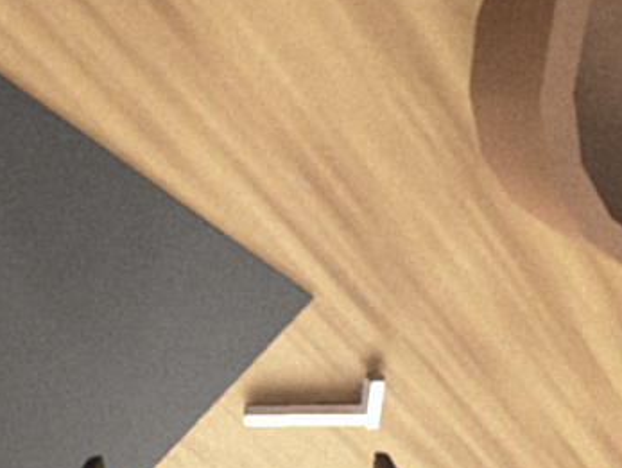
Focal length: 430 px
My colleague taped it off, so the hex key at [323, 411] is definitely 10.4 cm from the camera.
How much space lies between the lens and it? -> The camera sees the hex key at [323, 411] at a depth of 10.4 cm.
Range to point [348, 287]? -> The camera sees point [348, 287] at a depth of 9.7 cm.
